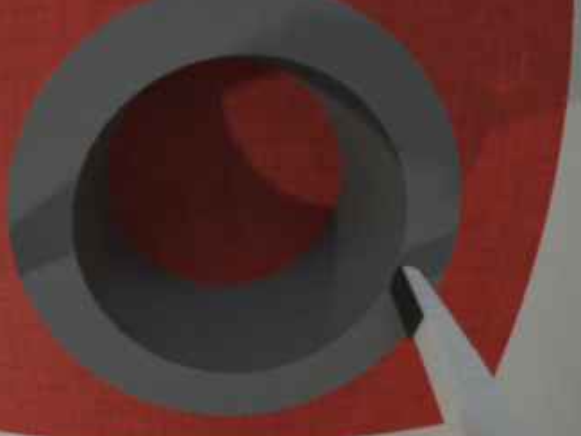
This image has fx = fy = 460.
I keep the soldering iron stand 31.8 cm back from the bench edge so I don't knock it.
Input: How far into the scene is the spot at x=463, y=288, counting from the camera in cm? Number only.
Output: 18
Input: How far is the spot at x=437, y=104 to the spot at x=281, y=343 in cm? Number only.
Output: 7.3
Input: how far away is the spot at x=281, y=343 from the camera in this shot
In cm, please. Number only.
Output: 12.1
